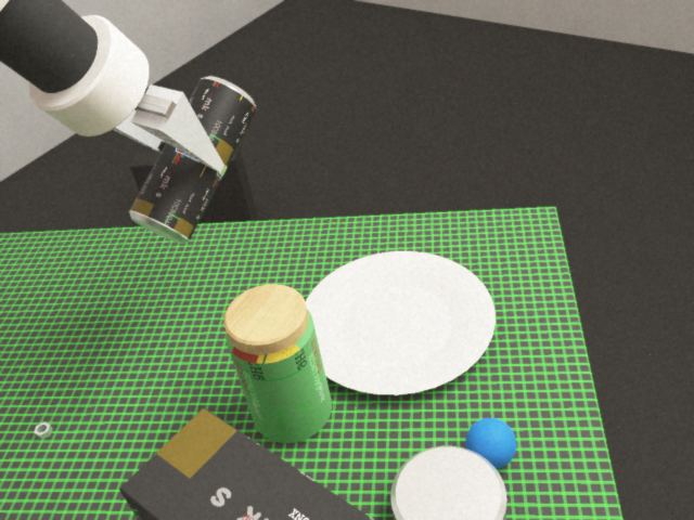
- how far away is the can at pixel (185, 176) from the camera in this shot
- I'd say 58 centimetres.
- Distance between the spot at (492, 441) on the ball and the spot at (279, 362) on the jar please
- Around 18 centimetres, point to point.
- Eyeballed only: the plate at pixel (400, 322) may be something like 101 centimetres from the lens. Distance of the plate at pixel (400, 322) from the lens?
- Depth: 71 centimetres.
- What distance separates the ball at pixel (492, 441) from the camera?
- Somewhere near 56 centimetres.
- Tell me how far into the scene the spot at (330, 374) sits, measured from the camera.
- Approximately 66 centimetres.
